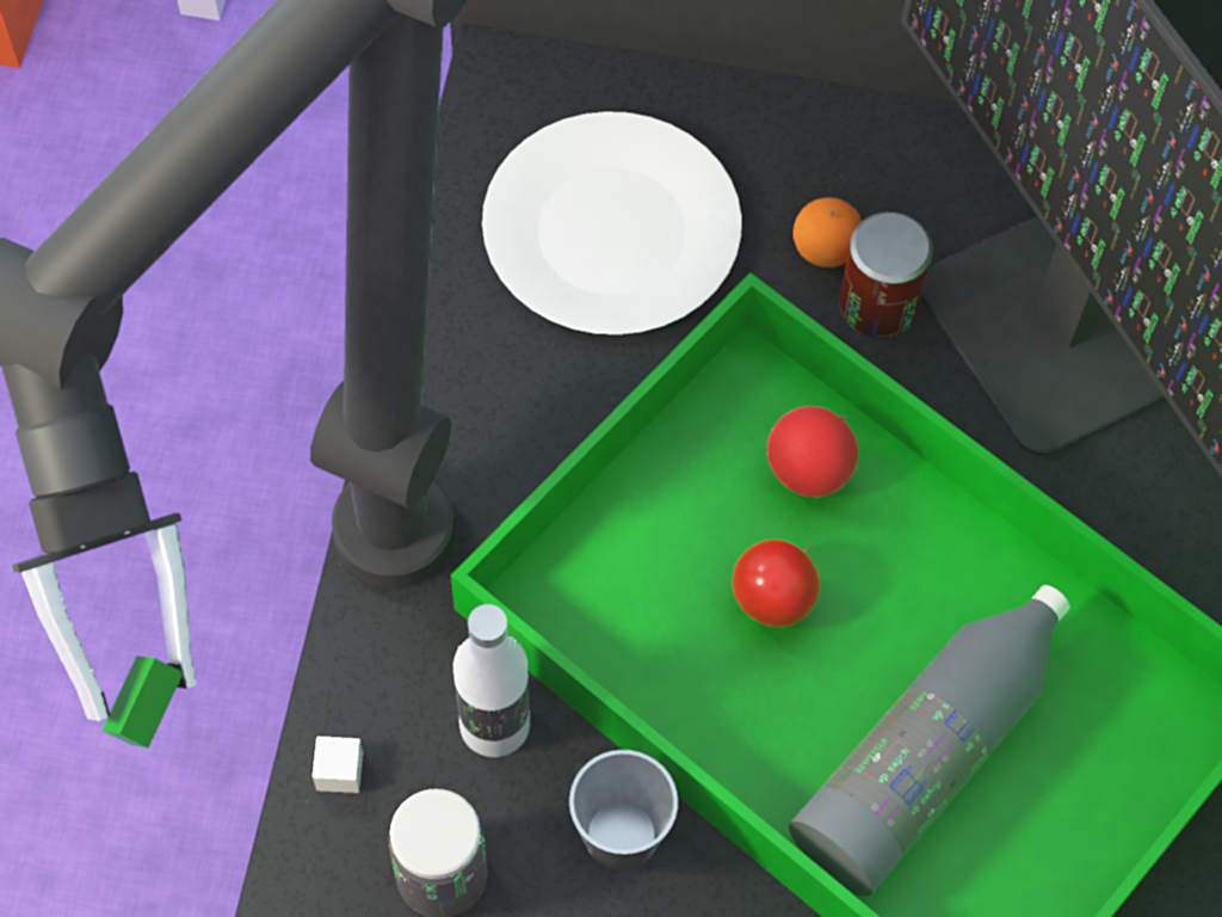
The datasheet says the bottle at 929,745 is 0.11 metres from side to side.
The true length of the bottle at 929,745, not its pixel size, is 0.4 metres.
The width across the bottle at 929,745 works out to 0.11 metres.
